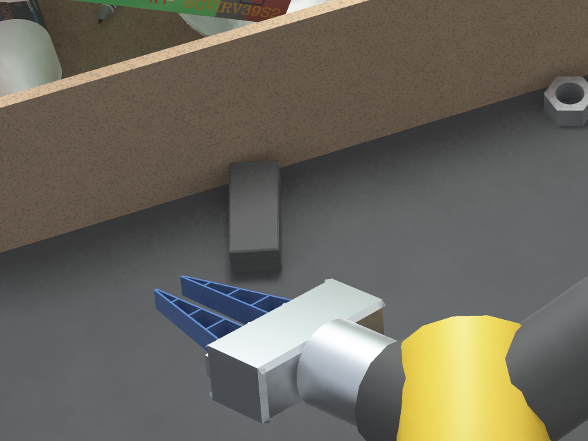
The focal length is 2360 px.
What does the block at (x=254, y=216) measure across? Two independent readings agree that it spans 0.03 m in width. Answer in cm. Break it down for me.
True size = 3.0 cm (from the question)
No estimate is needed, so the answer is 3.0 cm.
